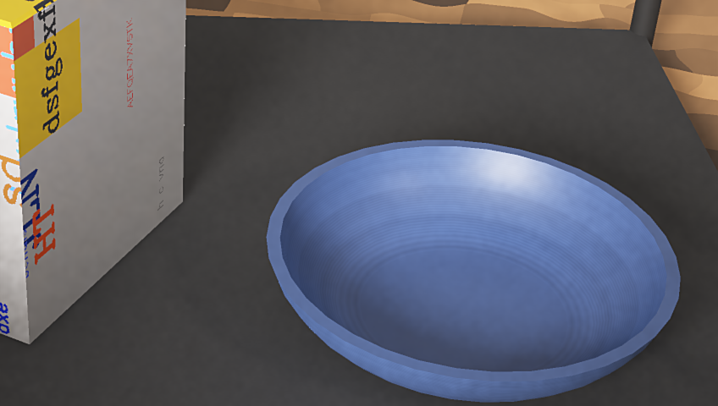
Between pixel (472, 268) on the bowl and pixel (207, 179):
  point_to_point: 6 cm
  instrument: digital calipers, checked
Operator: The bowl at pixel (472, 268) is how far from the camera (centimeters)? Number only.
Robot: 27.7
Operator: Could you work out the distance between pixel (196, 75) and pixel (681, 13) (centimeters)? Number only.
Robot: 14.3
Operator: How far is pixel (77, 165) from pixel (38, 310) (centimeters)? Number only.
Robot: 2.6
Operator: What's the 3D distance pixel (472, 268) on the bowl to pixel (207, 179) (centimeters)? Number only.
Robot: 6
